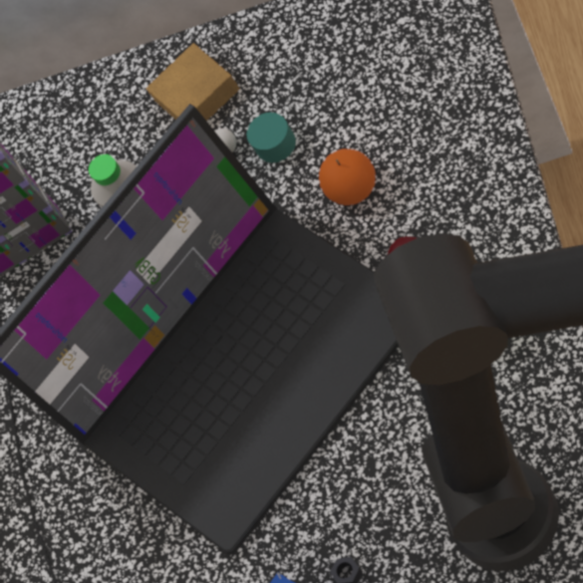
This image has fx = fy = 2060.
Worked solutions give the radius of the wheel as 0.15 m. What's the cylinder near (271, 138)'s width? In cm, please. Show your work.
Distance ≈ 221.1 cm
Edges: (253, 149), (288, 126)
Size in pixels = √((288 - 253)² + (149 - 126)²) = 42 px
Real size = distance × size in pixels / focal length = 221.1 × 42 / 2060 = 4.5 cm
